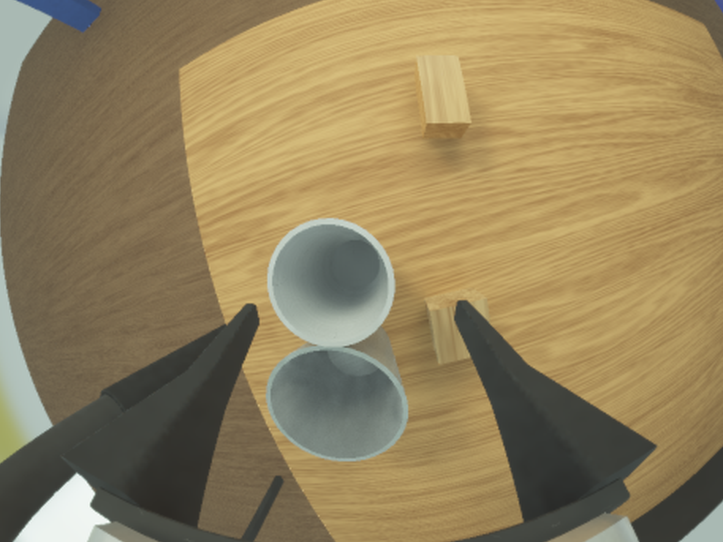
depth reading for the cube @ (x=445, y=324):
20.4 cm
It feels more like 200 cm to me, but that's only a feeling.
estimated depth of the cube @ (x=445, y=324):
20.4 cm
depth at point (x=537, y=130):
21.4 cm
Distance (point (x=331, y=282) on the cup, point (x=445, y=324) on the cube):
9.7 cm
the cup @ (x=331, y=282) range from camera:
23.6 cm
